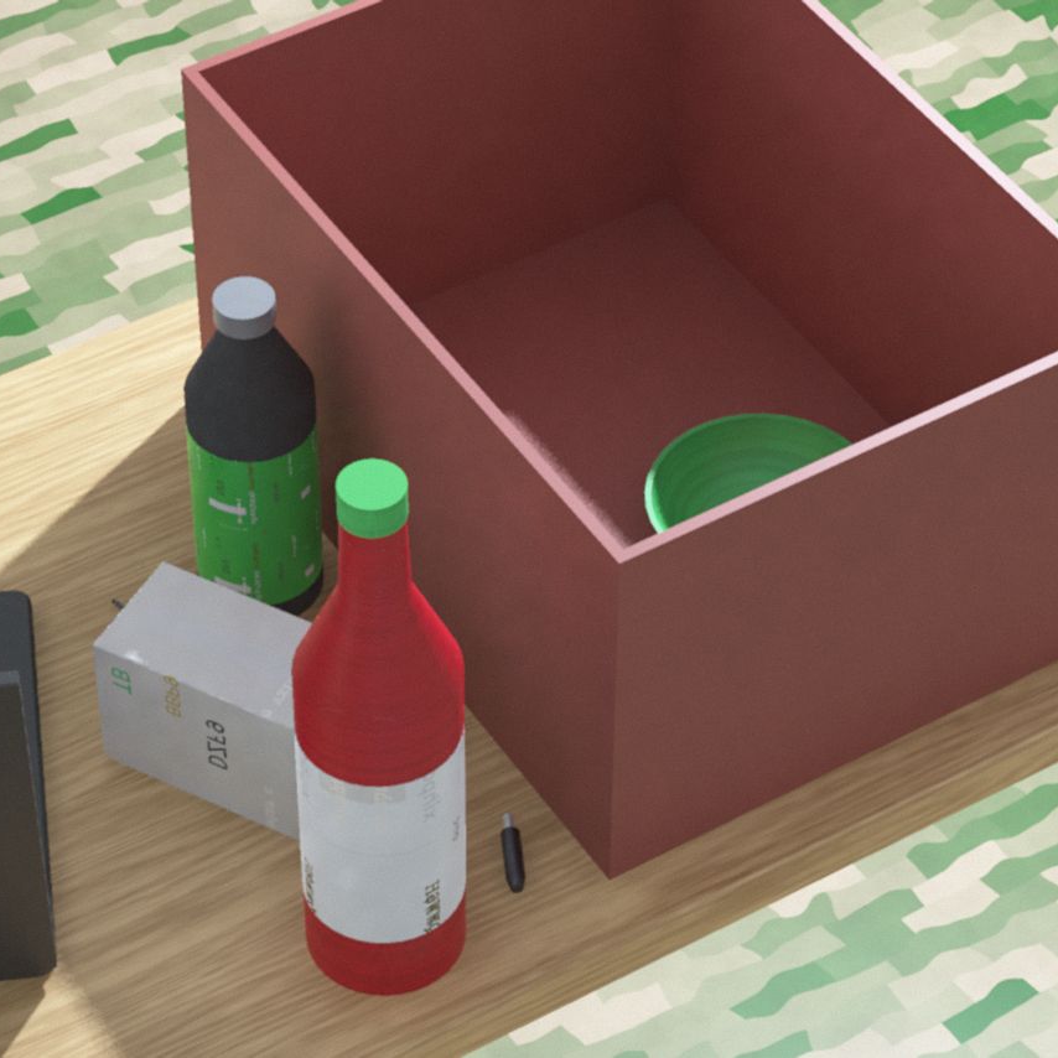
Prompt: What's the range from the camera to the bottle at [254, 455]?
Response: Its depth is about 1.96 m.

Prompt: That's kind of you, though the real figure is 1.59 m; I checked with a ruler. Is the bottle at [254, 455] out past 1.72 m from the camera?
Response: no

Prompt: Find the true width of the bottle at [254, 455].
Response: 0.05 m wide.

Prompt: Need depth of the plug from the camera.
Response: That's 1.57 m.

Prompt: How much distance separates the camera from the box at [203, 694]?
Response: The camera is 1.55 m from the box at [203, 694].

